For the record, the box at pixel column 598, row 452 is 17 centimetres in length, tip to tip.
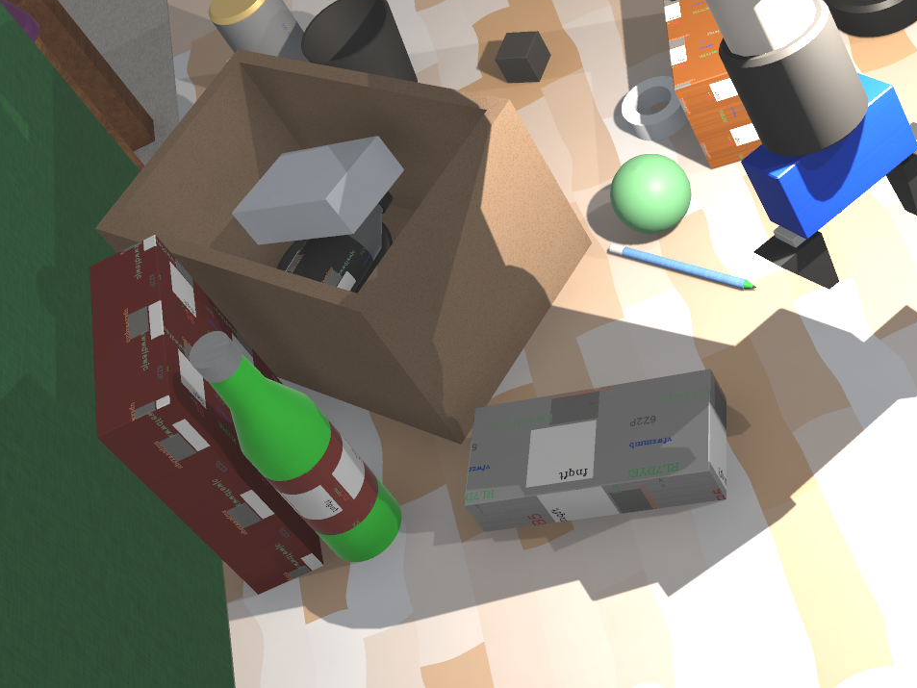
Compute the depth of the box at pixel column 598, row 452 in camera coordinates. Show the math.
Real span = 17.0 cm (as stated)
Opposite edges: (468, 468), (726, 433)
Apparent span = sqrt((726 - 468)**2 + (468 - 433)**2) = 260 px
Focal length ~ 1670 px
Depth = focal length * real span / apparent span = 1670 * 17.0 / 260 = 109.2 cm
